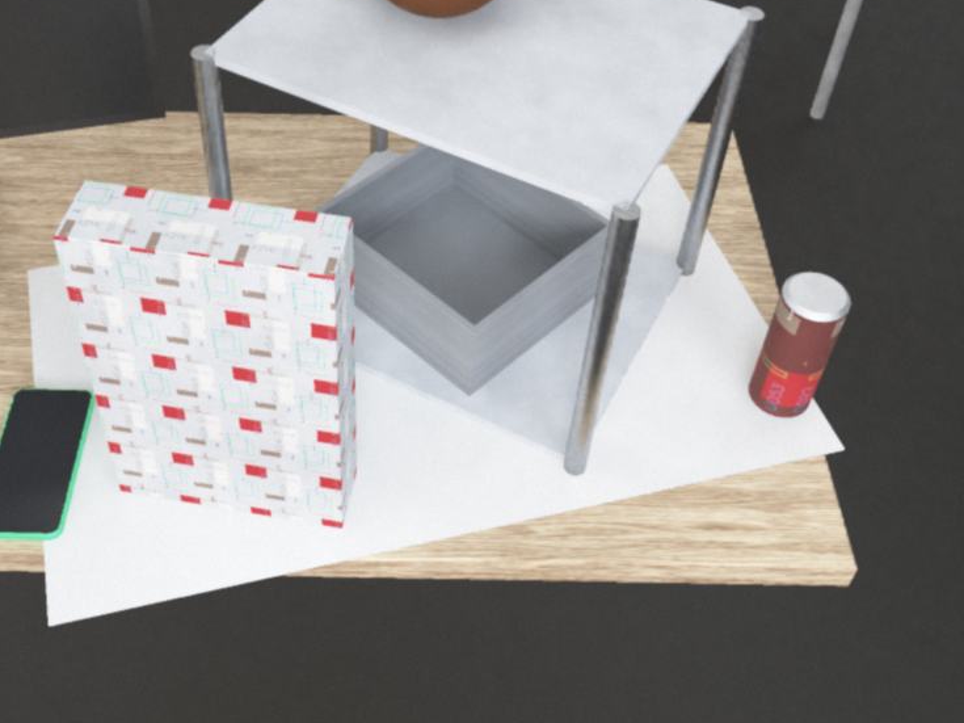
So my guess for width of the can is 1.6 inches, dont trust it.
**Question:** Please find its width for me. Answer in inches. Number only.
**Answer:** 2

